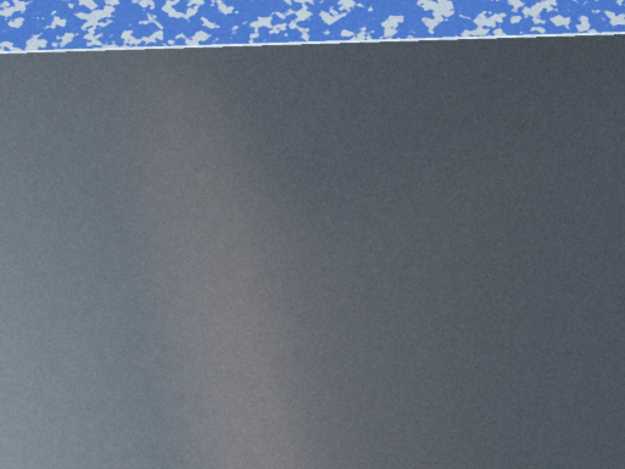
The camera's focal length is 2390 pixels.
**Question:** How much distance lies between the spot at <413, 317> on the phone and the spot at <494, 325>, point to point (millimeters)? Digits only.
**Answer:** 9

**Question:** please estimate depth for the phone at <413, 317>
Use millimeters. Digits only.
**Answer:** 259

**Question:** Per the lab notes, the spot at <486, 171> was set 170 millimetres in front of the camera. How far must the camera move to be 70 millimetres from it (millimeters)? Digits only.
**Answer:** 100

